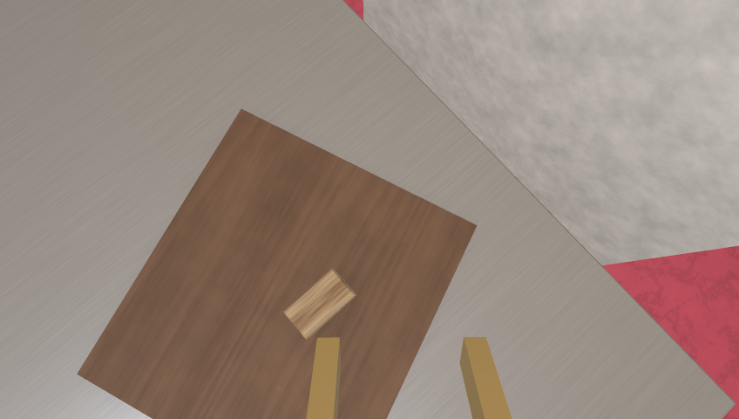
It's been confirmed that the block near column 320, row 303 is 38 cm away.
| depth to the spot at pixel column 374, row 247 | 43 cm |
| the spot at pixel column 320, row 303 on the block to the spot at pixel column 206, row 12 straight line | 36 cm |
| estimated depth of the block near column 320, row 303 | 38 cm |
